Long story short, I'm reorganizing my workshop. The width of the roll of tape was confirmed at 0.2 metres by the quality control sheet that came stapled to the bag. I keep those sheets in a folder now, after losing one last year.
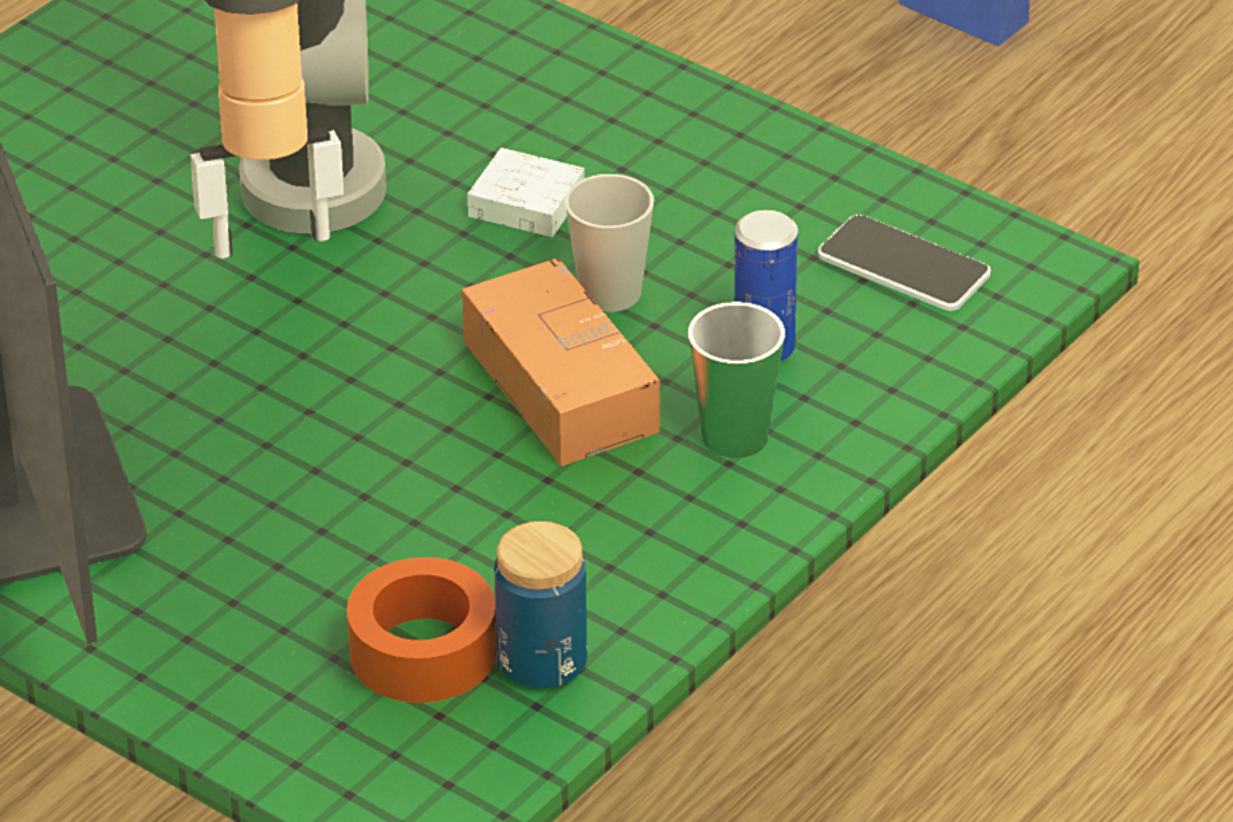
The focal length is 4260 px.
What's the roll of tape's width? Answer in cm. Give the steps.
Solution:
Real size = 20.0 cm (your figure)
So the width is 20.0 cm.
